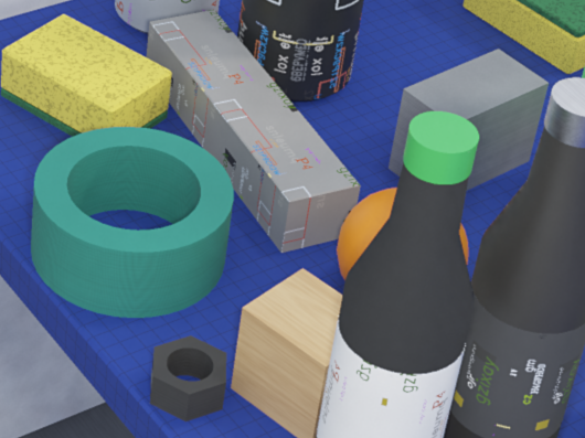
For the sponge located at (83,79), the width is 7 cm.
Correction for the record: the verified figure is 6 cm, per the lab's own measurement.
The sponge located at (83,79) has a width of 6 cm.
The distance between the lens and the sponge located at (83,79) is 101 cm.
